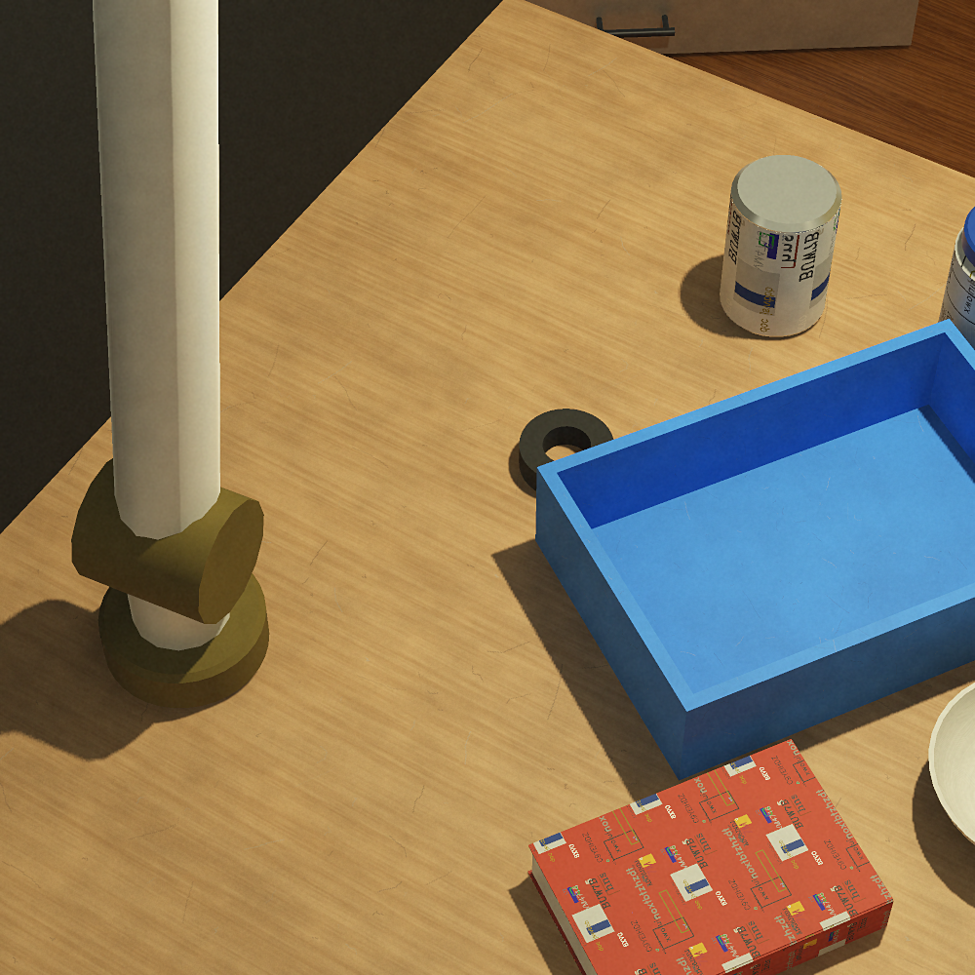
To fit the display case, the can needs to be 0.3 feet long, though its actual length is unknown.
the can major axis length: 0.4 feet
